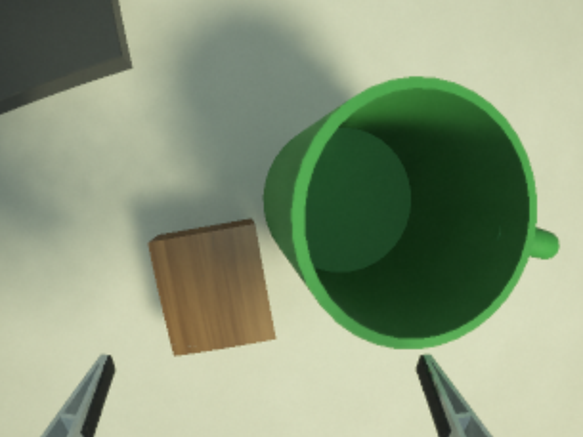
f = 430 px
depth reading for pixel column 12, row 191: 17.2 cm.
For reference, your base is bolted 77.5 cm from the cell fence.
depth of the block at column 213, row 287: 16.4 cm.
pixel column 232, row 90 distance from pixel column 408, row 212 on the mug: 9.6 cm.
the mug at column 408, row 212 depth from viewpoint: 19.4 cm.
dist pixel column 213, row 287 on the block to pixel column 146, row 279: 4 cm.
